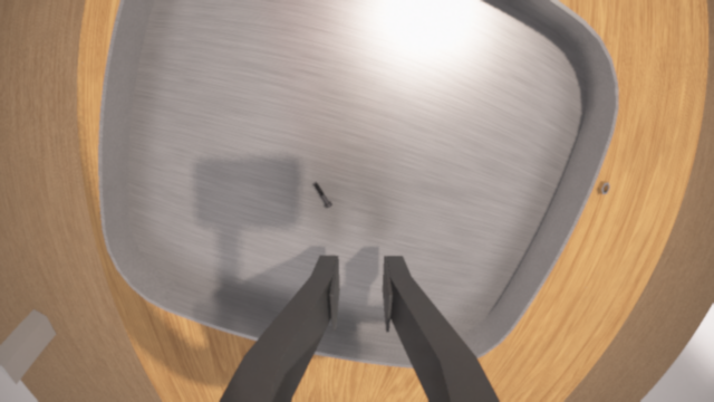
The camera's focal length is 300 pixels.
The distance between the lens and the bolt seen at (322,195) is 16.8 cm.
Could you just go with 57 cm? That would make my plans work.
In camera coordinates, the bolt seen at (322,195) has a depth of 16.8 cm.
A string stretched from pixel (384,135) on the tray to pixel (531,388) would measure 35.6 cm.
